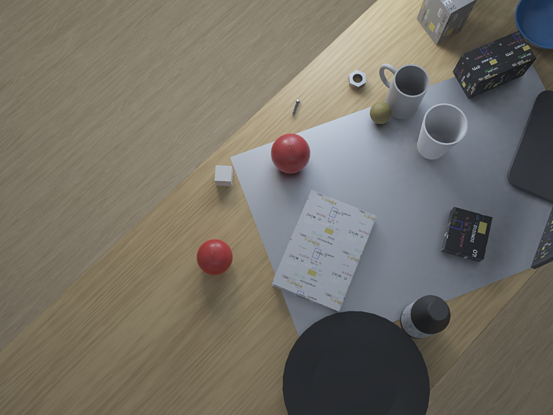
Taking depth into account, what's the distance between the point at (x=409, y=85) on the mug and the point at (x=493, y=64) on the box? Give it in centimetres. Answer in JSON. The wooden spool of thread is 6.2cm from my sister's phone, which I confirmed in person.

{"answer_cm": 16.2}

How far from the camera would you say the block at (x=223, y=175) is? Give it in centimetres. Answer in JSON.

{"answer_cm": 124}

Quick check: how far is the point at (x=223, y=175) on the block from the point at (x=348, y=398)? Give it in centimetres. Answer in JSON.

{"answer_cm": 46.2}

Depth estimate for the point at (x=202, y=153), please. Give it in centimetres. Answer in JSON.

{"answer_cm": 210.3}

